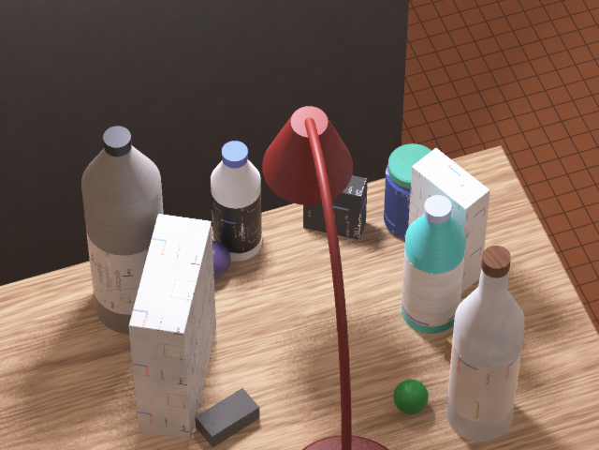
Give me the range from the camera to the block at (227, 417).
281 centimeters
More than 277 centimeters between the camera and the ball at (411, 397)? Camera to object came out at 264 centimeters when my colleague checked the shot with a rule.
nope
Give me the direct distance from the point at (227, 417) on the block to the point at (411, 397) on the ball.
20 centimeters
